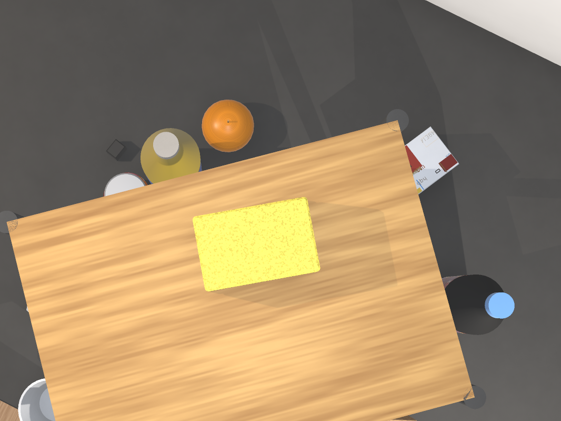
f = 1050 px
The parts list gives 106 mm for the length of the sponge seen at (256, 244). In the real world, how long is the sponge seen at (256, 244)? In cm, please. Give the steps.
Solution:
Actual size: about 10.6 cm, as given
Answer: 10.6 cm
